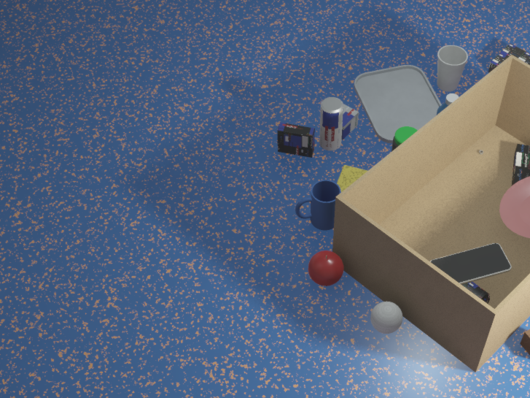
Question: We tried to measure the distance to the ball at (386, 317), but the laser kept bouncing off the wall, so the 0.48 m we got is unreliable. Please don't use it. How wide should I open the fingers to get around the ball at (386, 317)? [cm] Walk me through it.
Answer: Depth ~ 182.3 cm
Edges: (370, 317), (402, 317)
Size in pixels = 402 - 370 = 32 px
Focal length ~ 890 px
Physical size = depth * size in pixels / focal length = 182.3 * 32 / 890 = 6.6 cm
